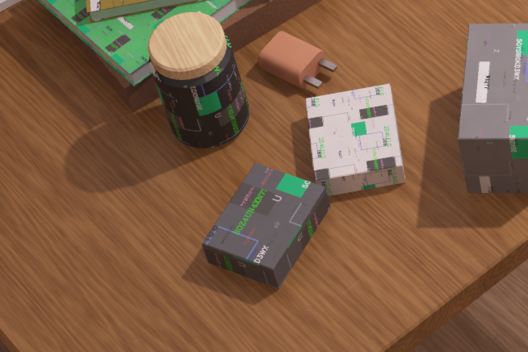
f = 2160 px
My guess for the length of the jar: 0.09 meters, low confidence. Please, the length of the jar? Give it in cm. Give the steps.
Distance from the camera ≈ 187.1 cm
Edge pixels: (176, 14), (220, 145)
Size in pixels = √((220 - 176)² + (145 - 14)²) = 138 px
True size = distance from the camera · size in pixels / focal length = 187.1 · 138 / 2160 = 12.0 cm
